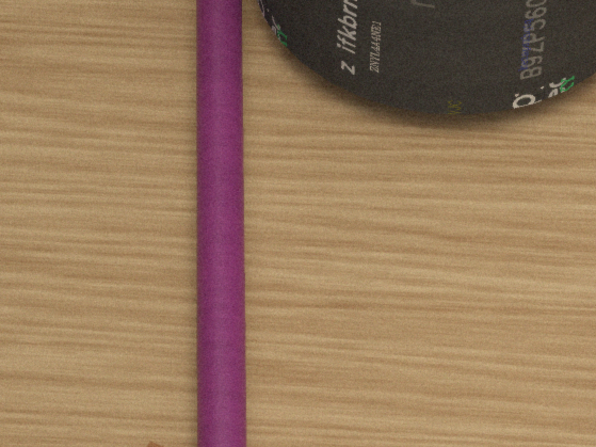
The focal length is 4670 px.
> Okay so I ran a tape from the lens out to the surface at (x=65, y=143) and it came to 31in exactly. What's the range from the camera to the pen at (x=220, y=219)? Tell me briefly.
The camera depth at the pen at (x=220, y=219) is 30.2in.
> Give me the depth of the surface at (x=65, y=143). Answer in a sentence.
The surface at (x=65, y=143) has a depth from the camera of 31in.
